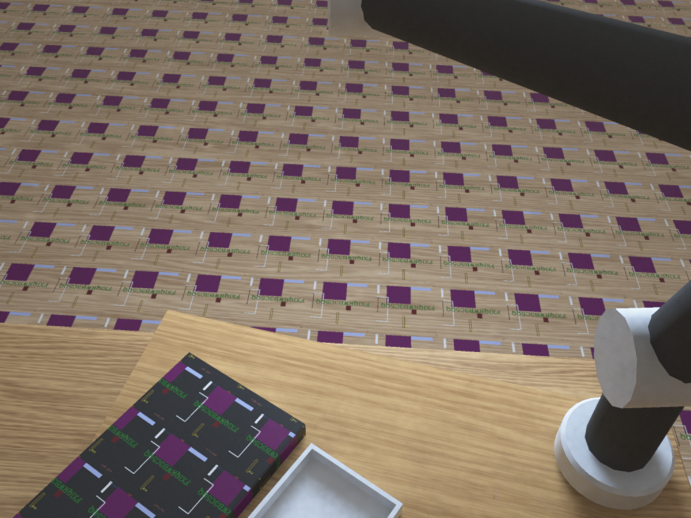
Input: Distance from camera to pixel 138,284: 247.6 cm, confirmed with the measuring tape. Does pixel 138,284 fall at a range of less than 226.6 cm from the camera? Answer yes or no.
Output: No.
